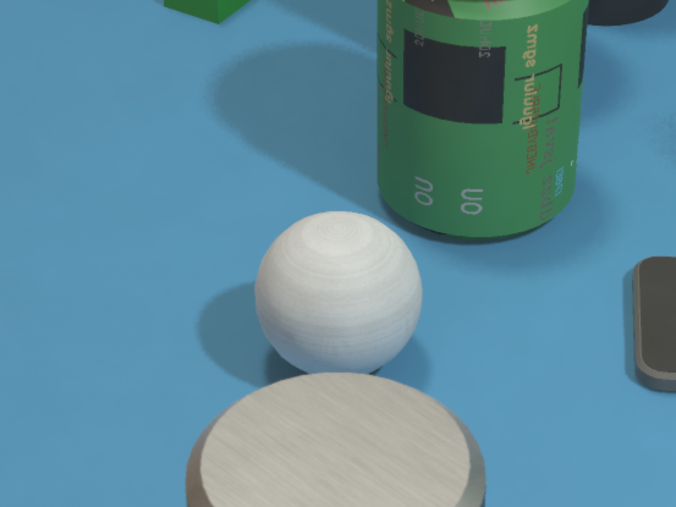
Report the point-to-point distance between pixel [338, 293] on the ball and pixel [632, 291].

126 millimeters

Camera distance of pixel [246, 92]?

813 millimeters

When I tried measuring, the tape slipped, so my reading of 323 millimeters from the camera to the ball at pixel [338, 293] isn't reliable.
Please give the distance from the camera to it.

630 millimeters

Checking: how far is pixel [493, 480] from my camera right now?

627 millimeters

